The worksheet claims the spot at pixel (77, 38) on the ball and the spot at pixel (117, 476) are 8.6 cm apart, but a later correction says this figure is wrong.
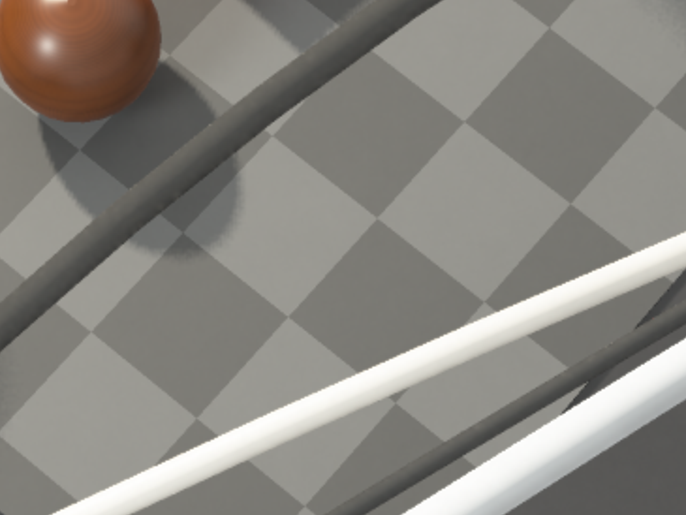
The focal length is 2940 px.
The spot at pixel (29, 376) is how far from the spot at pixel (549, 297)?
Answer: approx 27.7 cm
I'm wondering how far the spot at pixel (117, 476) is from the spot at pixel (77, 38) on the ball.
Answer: Around 10.2 cm, point to point.
